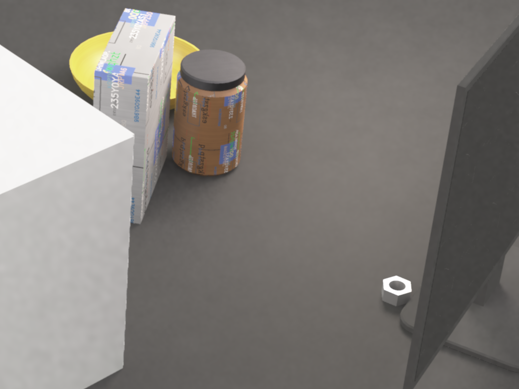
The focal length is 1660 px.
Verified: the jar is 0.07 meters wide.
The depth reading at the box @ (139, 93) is 1.54 meters.
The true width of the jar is 0.07 meters.
